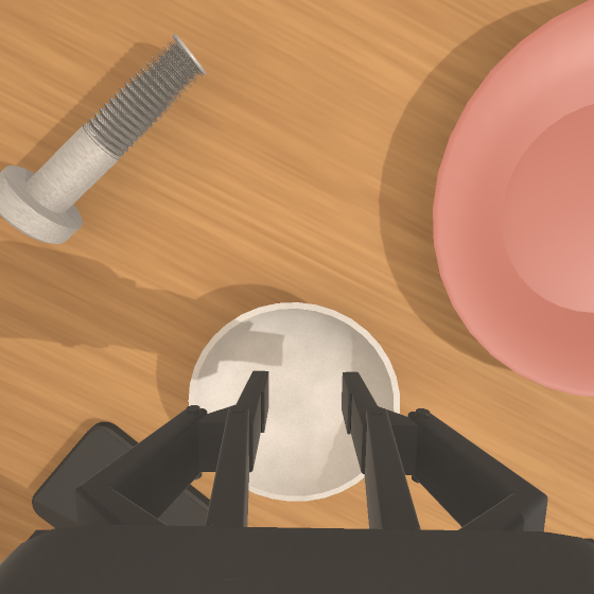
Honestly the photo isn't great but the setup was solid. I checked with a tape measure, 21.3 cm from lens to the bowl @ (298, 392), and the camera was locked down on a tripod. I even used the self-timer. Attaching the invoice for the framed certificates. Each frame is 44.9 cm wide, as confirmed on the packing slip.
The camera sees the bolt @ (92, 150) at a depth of 17.2 cm.
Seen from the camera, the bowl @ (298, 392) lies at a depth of 21.3 cm.
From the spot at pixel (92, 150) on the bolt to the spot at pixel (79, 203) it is 4.3 cm.
